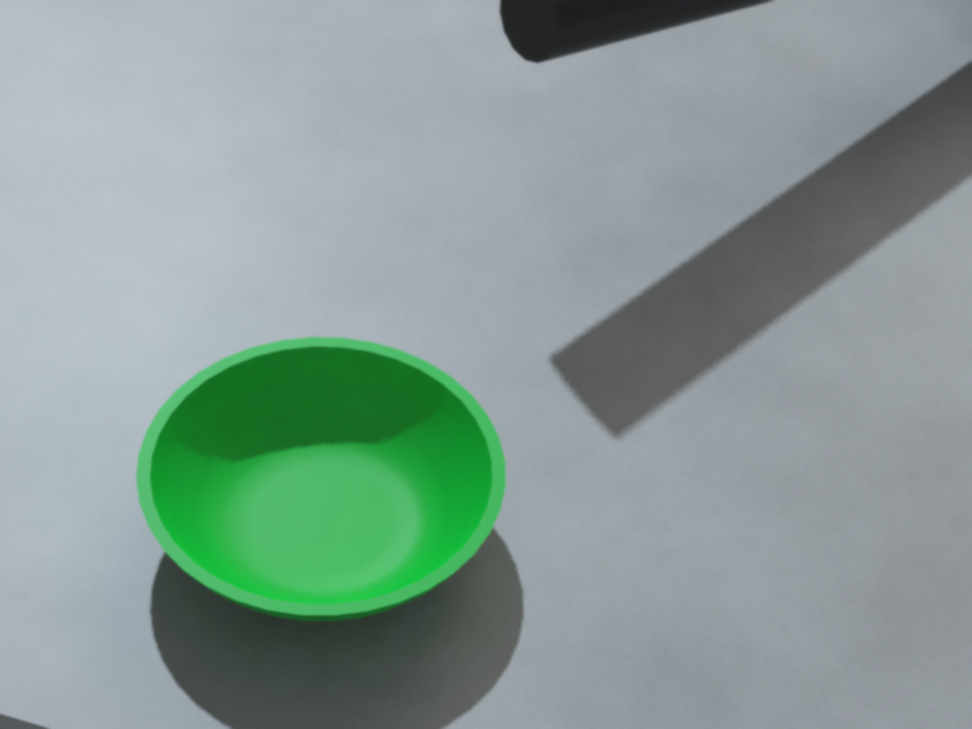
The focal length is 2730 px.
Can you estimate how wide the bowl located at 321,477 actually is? 81mm
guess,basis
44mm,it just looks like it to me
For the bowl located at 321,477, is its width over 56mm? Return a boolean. True
